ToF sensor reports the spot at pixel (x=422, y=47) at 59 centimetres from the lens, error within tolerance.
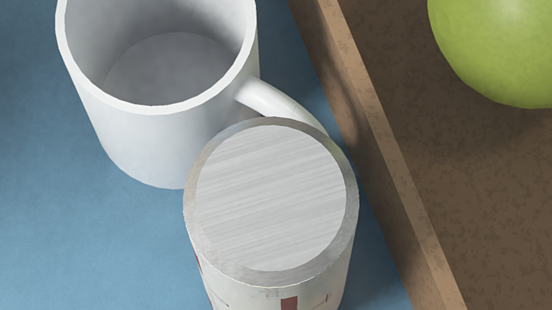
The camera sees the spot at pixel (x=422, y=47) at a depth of 59 centimetres.
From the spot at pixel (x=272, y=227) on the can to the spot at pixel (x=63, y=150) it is 16.8 centimetres.
